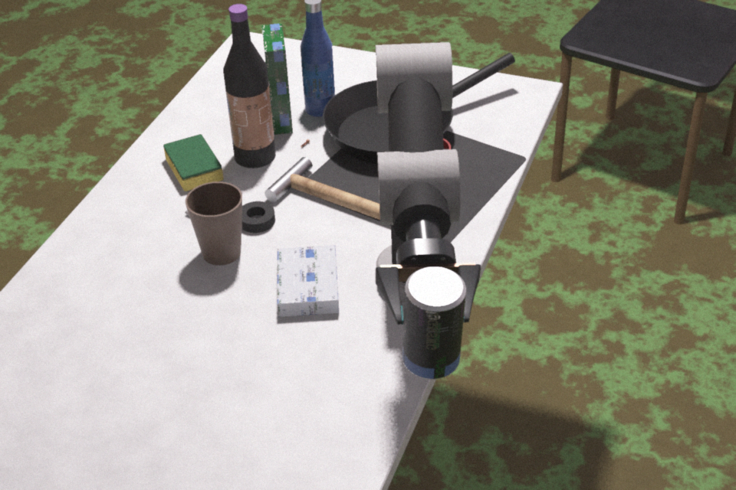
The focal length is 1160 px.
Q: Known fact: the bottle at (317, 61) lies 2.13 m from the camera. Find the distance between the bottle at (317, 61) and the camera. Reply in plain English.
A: The z-distance from the camera to the bottle at (317, 61) is 2.13 m.
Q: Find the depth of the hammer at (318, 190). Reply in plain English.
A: Relative to the camera, the hammer at (318, 190) sits at a depth of 2 m.
